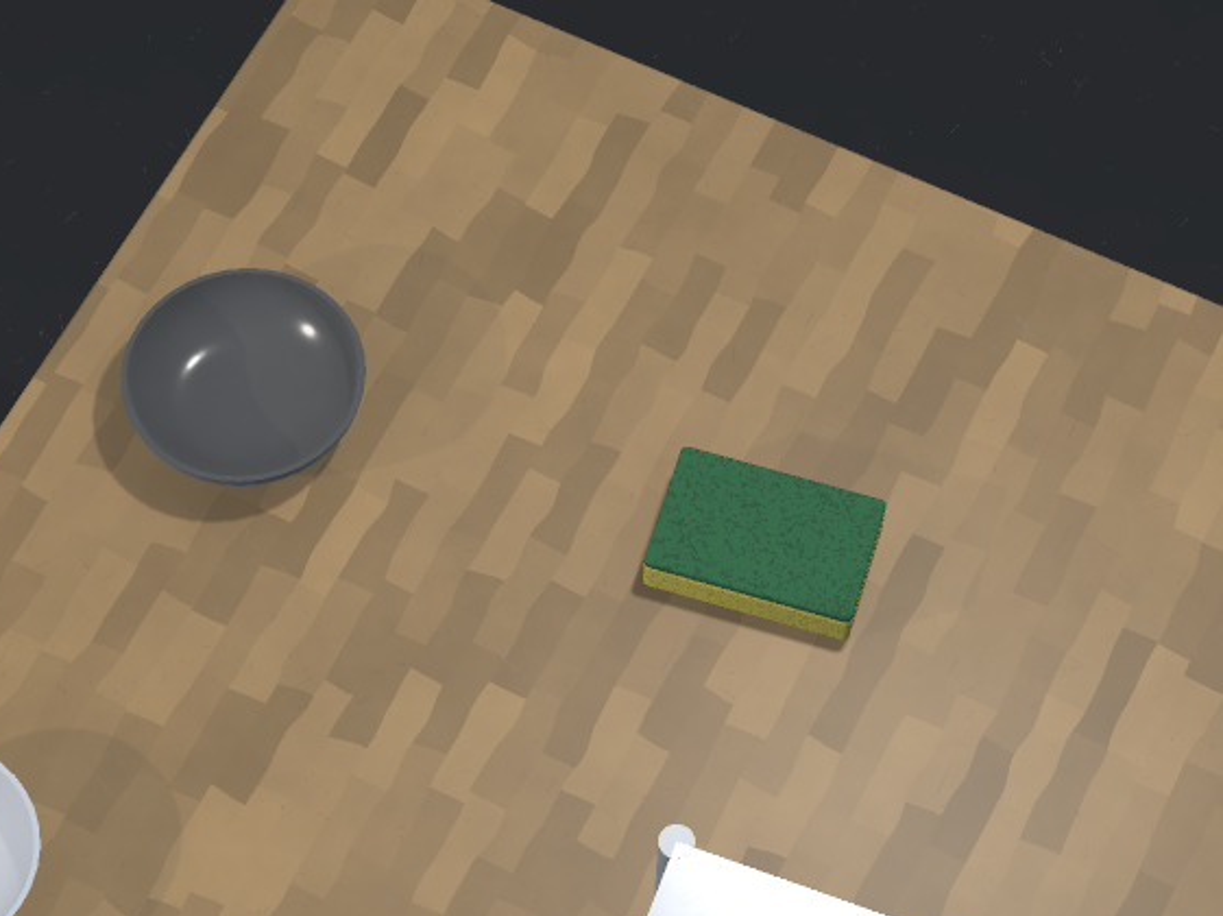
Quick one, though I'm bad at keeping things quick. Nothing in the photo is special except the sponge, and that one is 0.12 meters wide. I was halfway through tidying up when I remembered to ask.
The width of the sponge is 0.12 meters.
